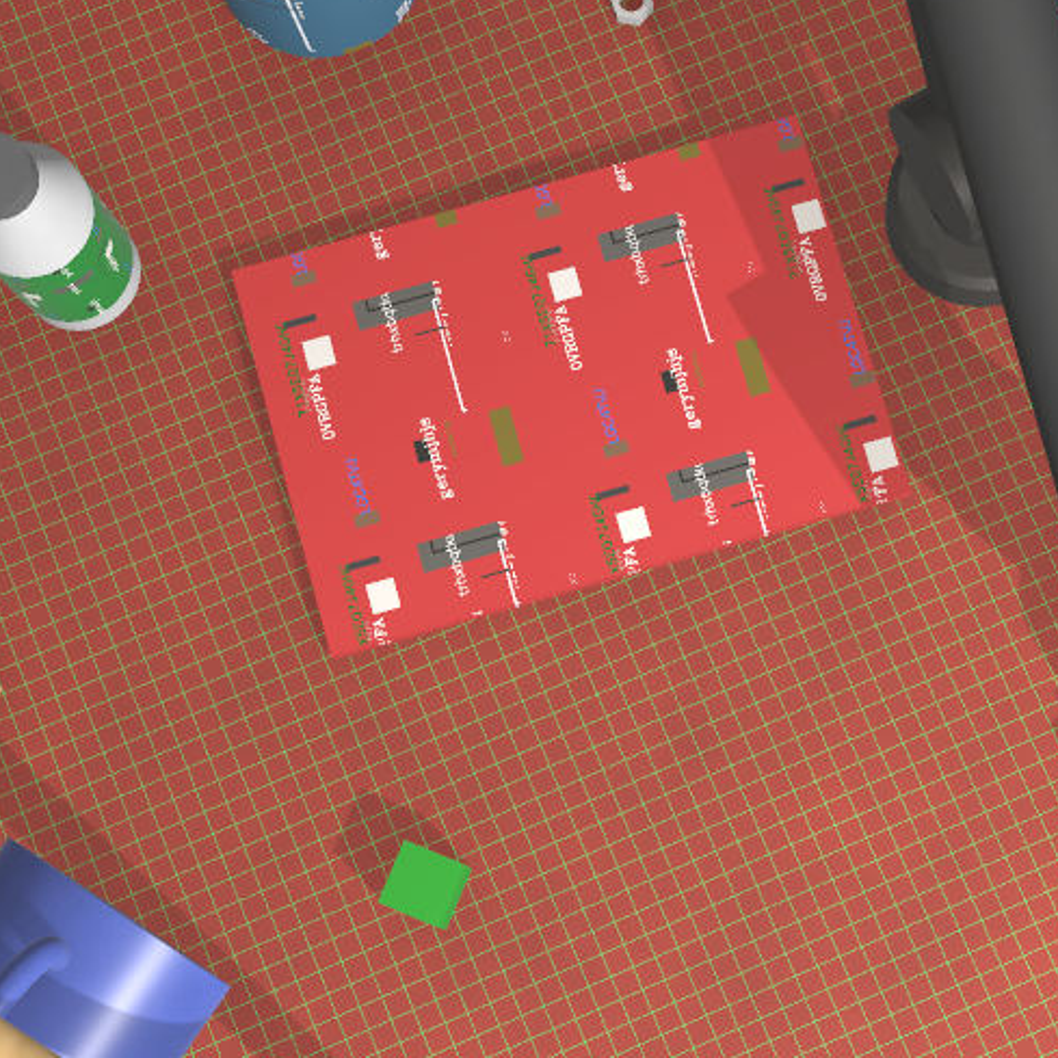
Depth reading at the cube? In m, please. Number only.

1.092

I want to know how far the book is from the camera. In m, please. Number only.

1.149

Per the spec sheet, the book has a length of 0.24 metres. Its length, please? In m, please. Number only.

0.24

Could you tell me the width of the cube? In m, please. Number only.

0.027

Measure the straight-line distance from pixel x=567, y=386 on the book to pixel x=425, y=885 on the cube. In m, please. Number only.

0.207

